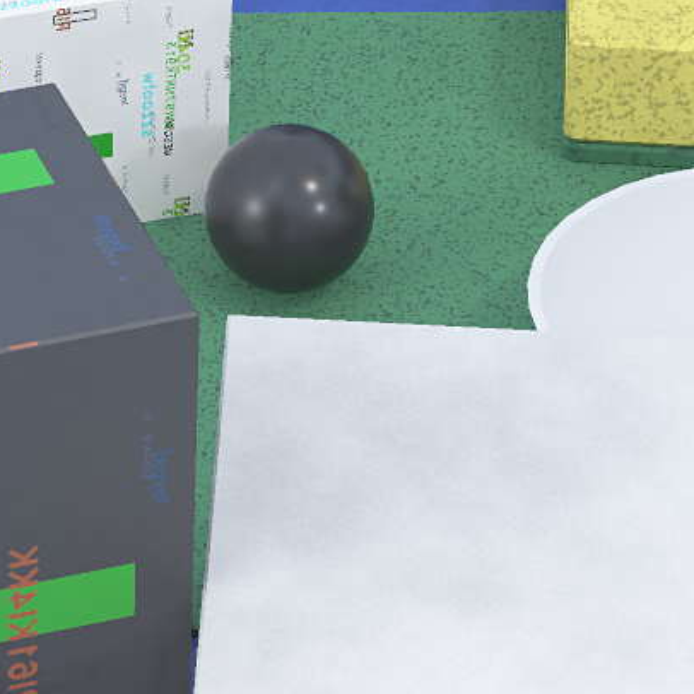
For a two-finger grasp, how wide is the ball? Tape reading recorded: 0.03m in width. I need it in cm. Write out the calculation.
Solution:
True size = 3.0 cm (your figure)
There's nothing to calculate: the width is 3.0 cm.
